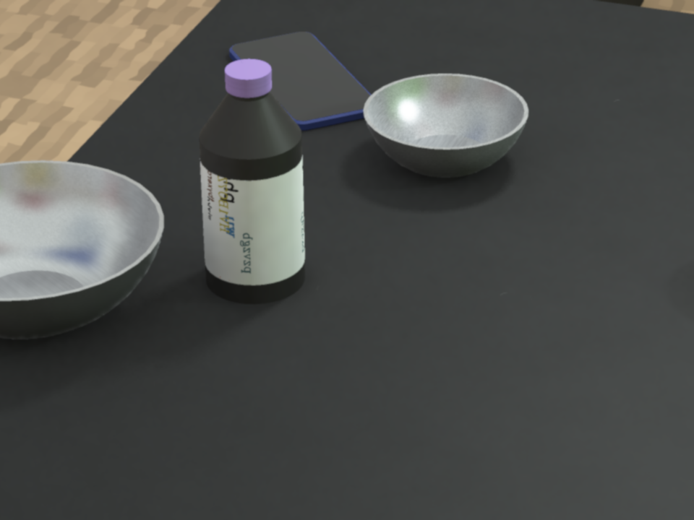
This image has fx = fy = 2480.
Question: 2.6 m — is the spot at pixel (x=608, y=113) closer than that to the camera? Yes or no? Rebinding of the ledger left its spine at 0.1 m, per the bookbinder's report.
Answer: Yes

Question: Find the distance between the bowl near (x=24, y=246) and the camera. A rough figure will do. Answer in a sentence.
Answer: The depth is 1.7 m.

